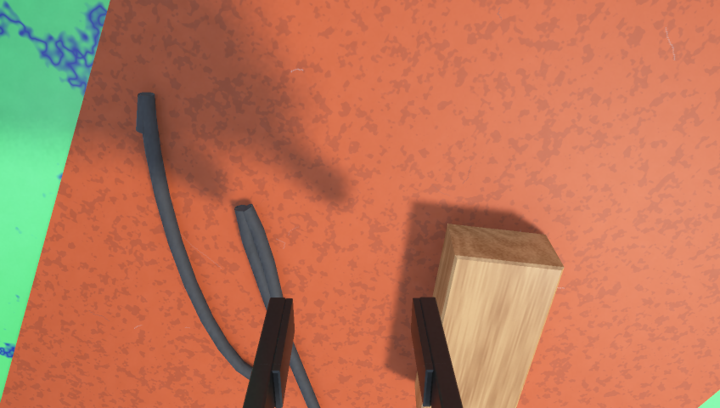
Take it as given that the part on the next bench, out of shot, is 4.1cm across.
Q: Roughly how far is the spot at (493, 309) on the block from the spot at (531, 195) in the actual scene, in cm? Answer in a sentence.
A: As the crow flies, the spot at (493, 309) on the block to the spot at (531, 195) is 4.8 centimetres.
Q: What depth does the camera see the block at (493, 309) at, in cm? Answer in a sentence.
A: The range from the camera to the block at (493, 309) is 19.5 centimetres.
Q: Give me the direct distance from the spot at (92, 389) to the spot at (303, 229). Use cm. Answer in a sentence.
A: A string stretched from the spot at (92, 389) to the spot at (303, 229) would measure 15.1 centimetres.
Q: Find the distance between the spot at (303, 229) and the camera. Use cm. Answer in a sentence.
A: The z-distance from the camera to the spot at (303, 229) is 21.3 centimetres.
